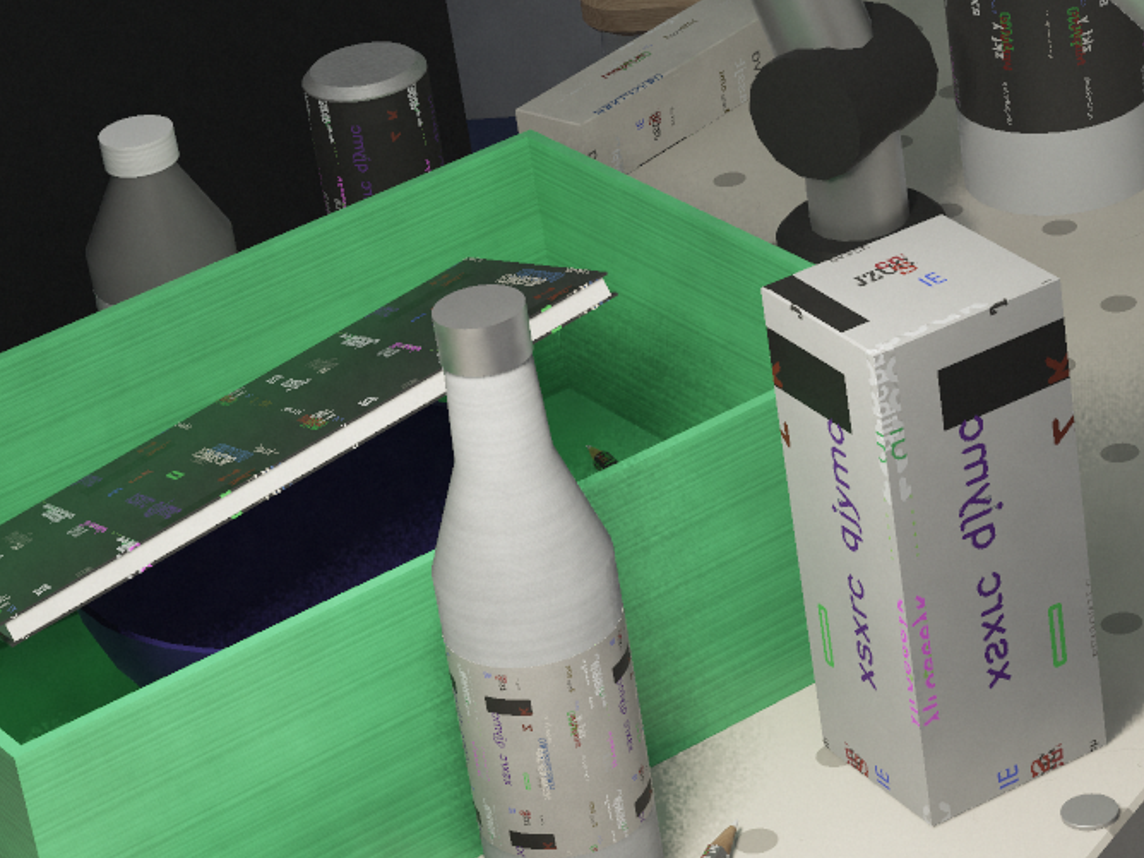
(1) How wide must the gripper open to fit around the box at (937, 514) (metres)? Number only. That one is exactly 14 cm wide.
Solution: 0.14
